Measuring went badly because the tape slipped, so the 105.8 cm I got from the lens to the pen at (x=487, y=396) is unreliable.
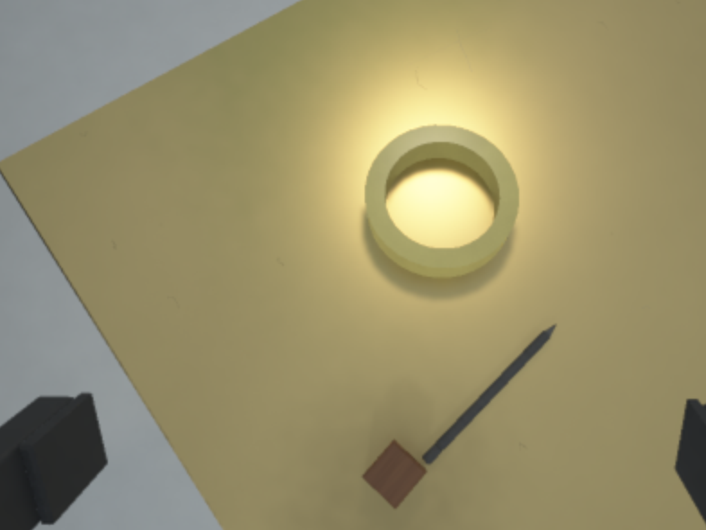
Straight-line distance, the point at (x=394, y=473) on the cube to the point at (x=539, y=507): 9.5 cm.
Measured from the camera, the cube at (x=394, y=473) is 30.9 cm away.
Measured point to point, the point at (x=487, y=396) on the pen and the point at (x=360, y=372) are 8.2 cm apart.
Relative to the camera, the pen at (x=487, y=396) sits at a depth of 33.3 cm.
